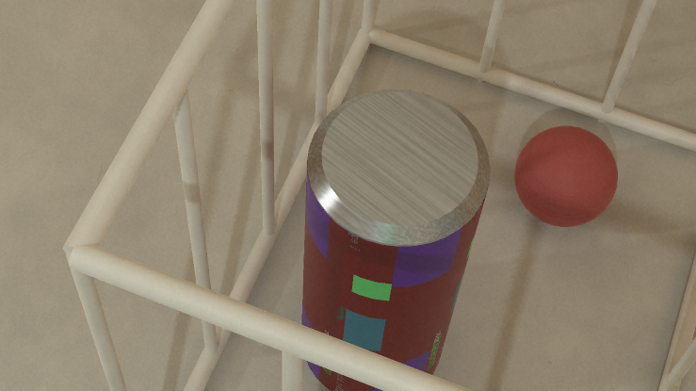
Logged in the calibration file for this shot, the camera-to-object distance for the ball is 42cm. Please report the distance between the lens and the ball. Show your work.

Distance ≈ 42.0 cm (your figure)
So the depth is 42.0 cm.
